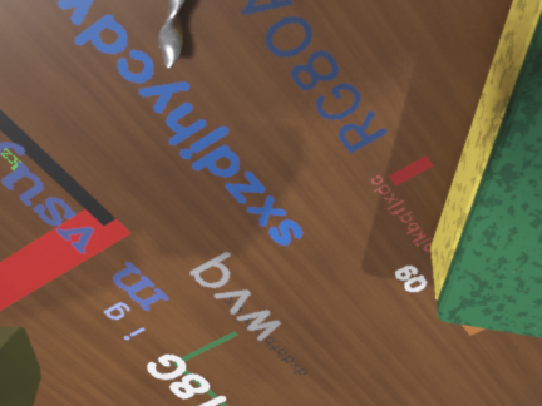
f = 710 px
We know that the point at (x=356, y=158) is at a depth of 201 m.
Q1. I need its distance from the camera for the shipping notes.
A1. 201 m can't be right. It looks like about 201 mm.

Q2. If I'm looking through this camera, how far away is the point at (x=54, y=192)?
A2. 221 mm

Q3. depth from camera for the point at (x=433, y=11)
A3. 173 mm

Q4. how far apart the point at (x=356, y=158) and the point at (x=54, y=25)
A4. 86 mm

